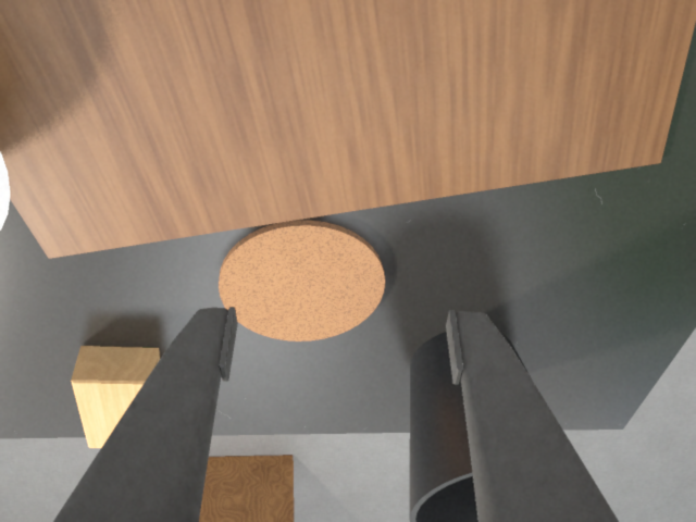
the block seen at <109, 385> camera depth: 13.4 inches.
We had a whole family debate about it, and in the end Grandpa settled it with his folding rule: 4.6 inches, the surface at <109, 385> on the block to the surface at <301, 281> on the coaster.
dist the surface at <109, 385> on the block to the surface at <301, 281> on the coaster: 4.6 inches.
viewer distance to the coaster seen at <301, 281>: 12.7 inches.
